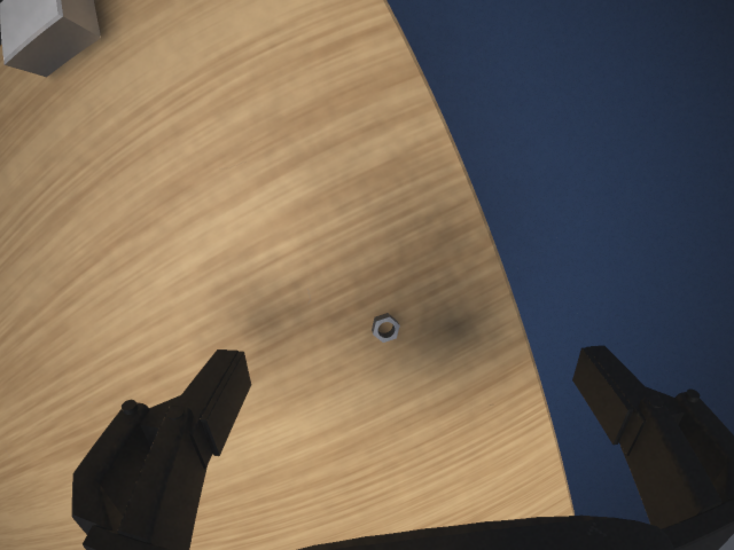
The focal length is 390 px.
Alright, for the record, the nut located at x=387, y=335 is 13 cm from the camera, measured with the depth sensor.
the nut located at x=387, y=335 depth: 13 cm
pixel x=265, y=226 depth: 11.9 cm
